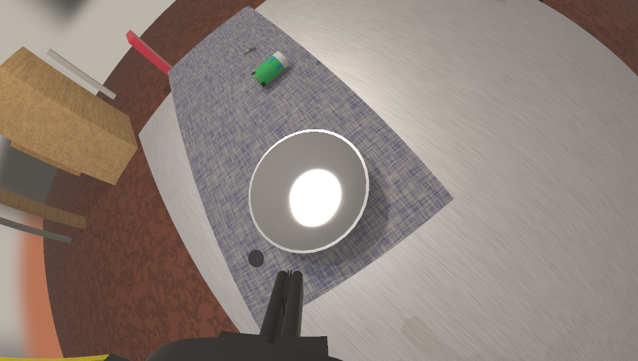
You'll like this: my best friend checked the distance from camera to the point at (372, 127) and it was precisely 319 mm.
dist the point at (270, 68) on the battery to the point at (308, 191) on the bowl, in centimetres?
About 22 cm.
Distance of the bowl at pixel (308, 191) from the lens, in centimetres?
About 31.5 cm.
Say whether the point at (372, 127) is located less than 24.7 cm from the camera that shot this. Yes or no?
No.
